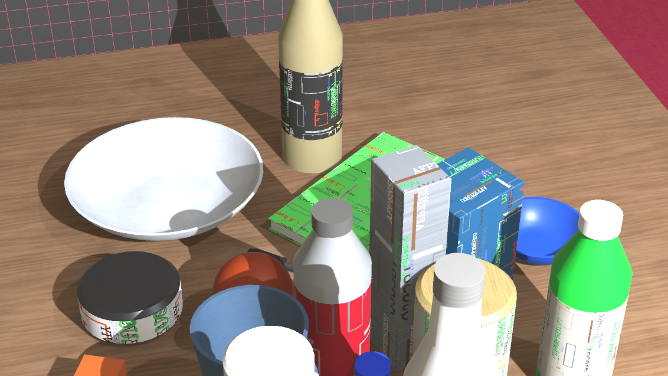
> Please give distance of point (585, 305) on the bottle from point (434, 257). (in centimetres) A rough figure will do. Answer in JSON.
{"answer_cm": 12}
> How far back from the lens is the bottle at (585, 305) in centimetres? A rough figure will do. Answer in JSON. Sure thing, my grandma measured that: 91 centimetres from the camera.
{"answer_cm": 91}
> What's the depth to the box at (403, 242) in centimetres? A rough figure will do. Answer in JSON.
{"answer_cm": 92}
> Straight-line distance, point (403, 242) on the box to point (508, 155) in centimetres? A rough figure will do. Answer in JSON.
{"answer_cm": 38}
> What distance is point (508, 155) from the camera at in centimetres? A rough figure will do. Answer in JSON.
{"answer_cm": 127}
